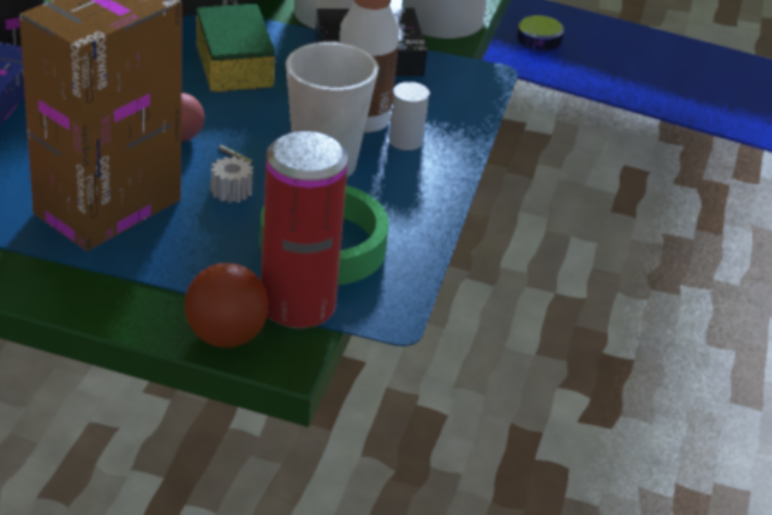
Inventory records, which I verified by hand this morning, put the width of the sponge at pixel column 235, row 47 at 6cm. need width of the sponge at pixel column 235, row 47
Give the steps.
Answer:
True size ≈ 6.0 cm (as stated)
Answer: 6.0 cm
